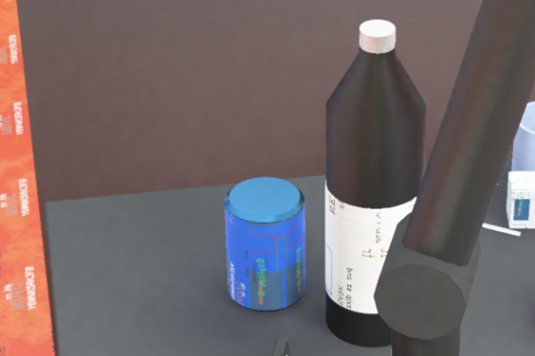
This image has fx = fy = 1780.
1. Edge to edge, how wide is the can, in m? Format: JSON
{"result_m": 0.07}
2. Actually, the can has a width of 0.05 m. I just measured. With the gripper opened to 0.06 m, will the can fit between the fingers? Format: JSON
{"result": true}
